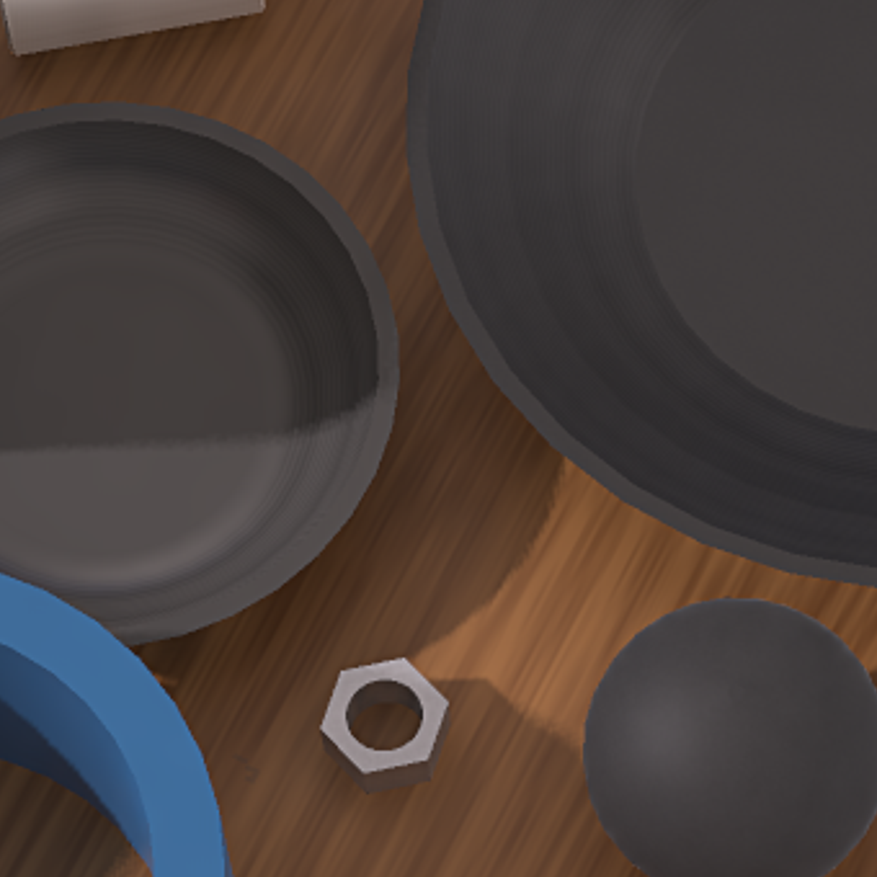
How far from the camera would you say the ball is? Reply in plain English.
Around 0.823 metres.
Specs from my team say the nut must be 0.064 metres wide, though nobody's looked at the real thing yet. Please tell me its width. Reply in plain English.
Something like 0.018 metres.
